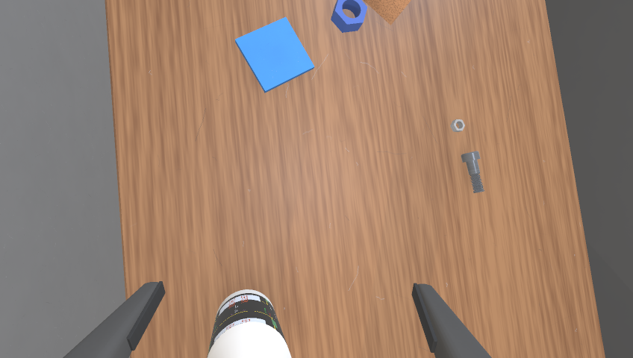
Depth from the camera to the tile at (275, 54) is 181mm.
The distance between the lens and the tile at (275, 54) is 181mm.
